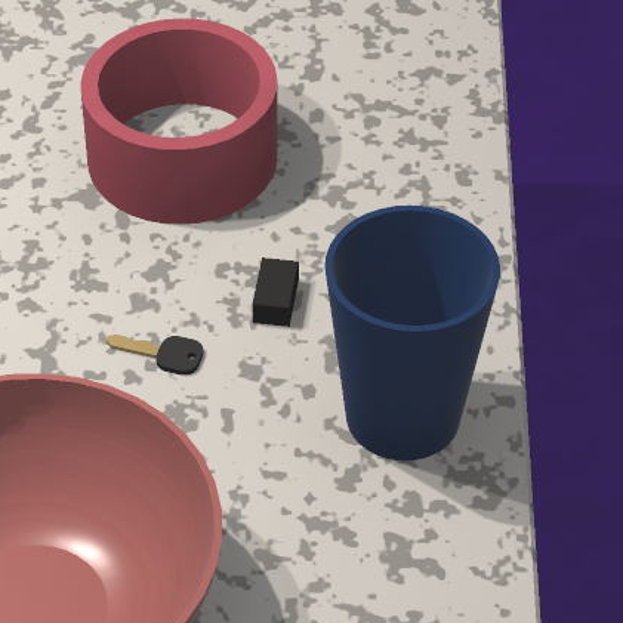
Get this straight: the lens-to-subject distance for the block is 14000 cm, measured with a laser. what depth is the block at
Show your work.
14000 cm can't be right, so I'll go by the picture.
Physical size ≈ 1.8 cm
Opposite edges: (256, 288), (295, 295)
Size in the image = √((295 − 256)² + (295 − 288)²) = 40 px
Focal length ≈ 2200 px
Distance from the camera = focal length × physical size / size in the image = 2200 × 1.8 / 40 = 99.0 cm
